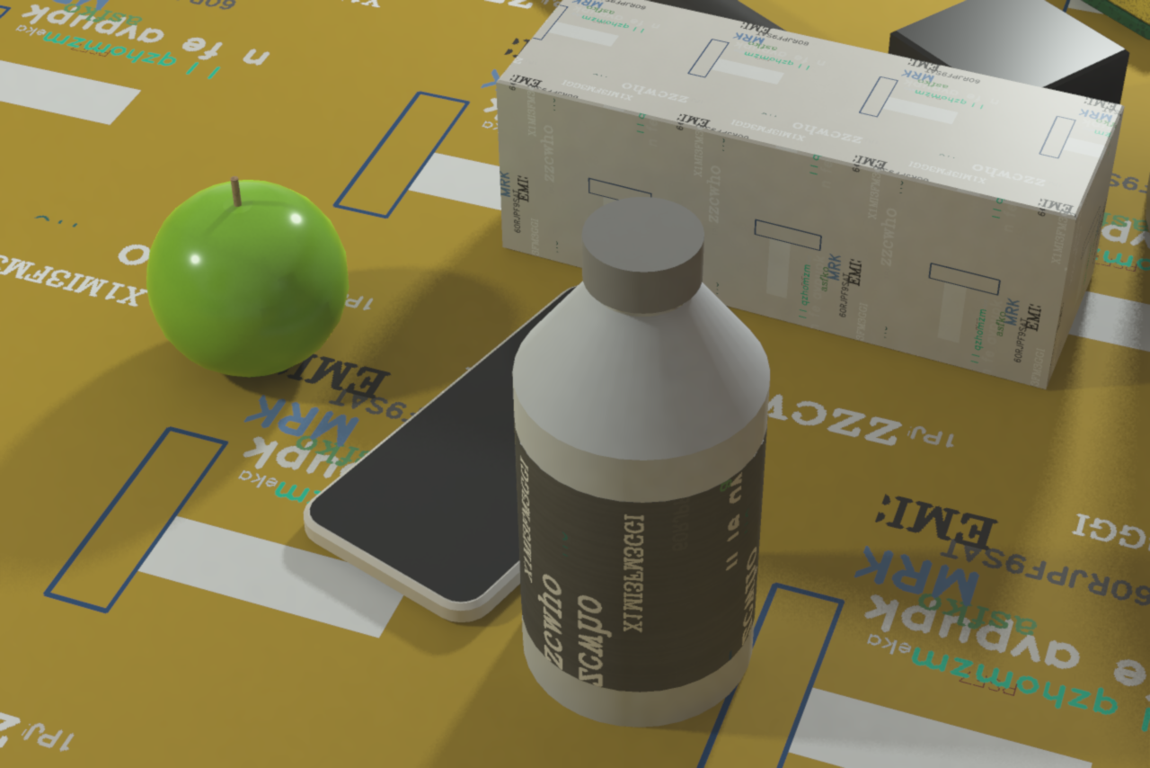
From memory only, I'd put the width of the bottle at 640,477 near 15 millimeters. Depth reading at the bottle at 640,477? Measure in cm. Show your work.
True size ≈ 6.4 cm
Edges: (516, 462), (764, 462)
Size in the image = 764 - 516 = 248 px
Focal length ≈ 2190 px
Depth = focal length × true size / size in the image = 2190 × 6.4 / 248 = 56.5 cm
